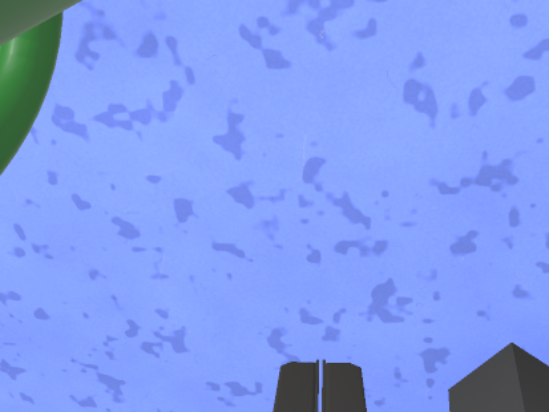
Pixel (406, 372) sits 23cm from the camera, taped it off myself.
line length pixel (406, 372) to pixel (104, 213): 13cm
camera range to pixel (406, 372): 23cm
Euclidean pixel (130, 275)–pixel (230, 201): 5cm
